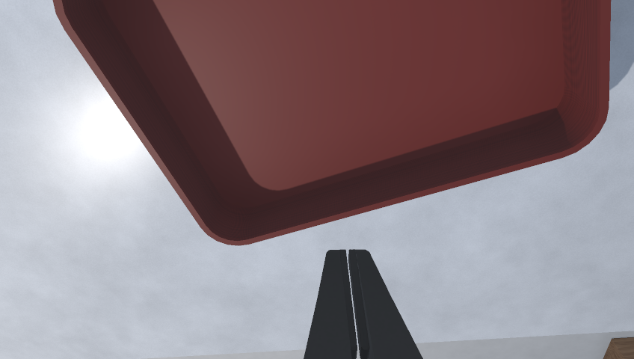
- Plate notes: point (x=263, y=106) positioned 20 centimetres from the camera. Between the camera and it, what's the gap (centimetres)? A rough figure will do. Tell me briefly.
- Point (x=263, y=106) sits 20 centimetres from the camera.
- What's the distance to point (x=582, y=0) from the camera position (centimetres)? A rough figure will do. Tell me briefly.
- Relative to the camera, point (x=582, y=0) sits at a depth of 15 centimetres.
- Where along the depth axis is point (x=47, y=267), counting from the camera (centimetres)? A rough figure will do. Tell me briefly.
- Point (x=47, y=267) is at a depth of 27 centimetres.
